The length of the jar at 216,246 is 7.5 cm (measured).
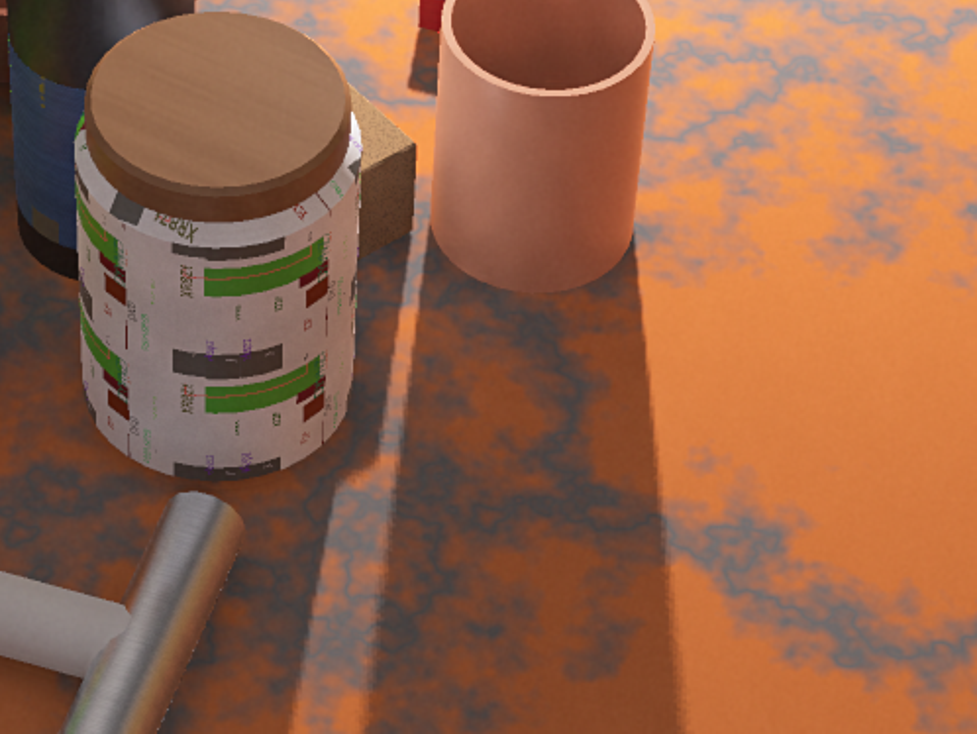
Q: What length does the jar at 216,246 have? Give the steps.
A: Actual size ≈ 7.5 cm (as stated)
No estimate is needed, so the answer is 7.5 cm.
